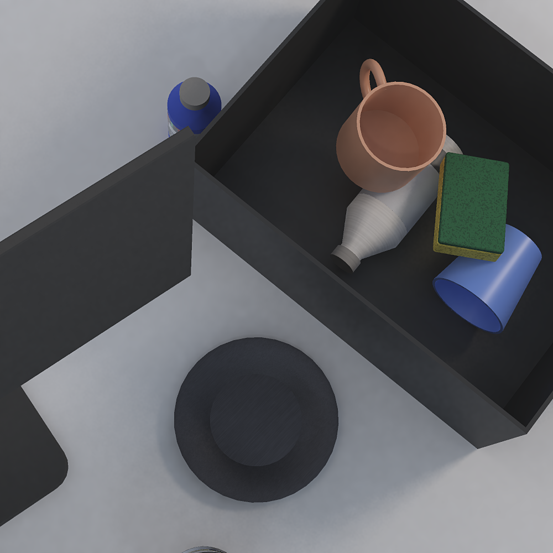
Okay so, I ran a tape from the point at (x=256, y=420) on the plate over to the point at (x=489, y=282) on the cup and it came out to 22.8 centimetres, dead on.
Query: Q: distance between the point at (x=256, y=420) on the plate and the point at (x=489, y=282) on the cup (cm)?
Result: 22.8
